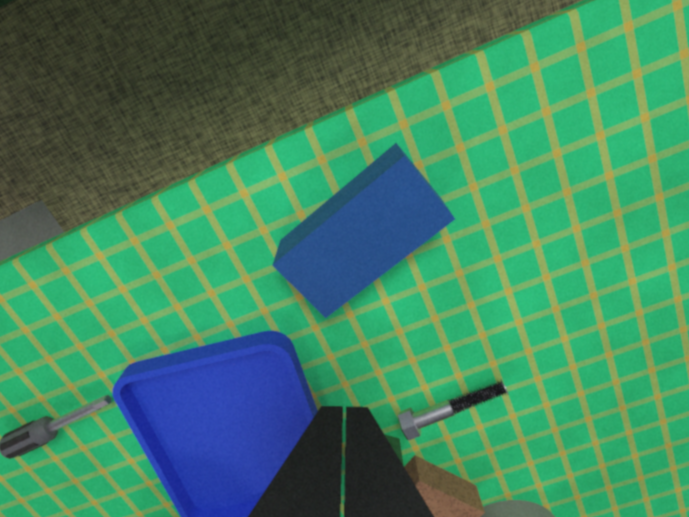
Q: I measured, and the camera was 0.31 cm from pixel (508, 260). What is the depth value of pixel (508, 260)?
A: That 0.31 cm doesn't fit this picture. I'd estimate 0.311 m.
